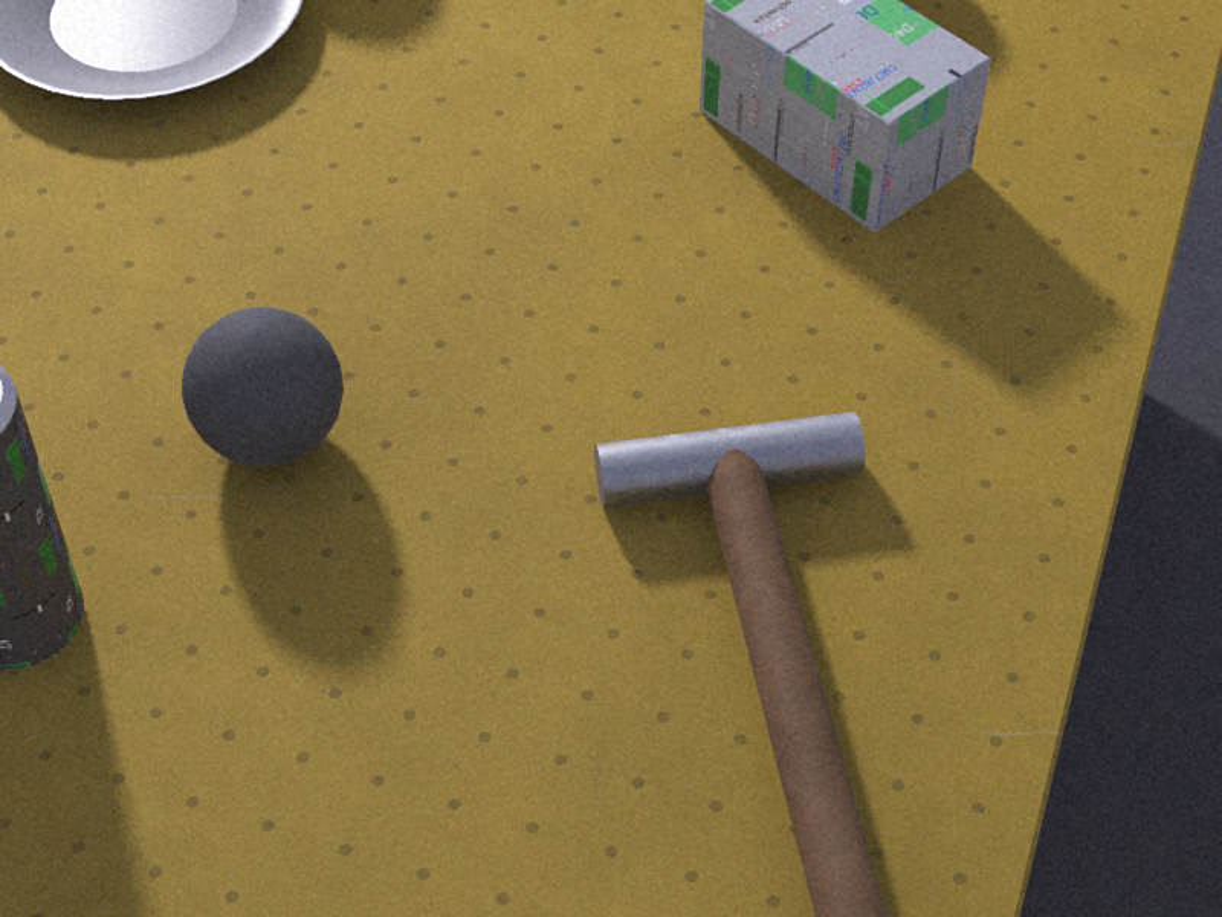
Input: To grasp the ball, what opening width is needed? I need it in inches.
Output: 2.6 in
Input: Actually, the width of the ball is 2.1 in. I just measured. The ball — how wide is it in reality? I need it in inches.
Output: 2.1 in
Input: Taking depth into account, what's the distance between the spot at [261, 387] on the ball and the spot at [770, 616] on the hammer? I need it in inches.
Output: 7.2 in
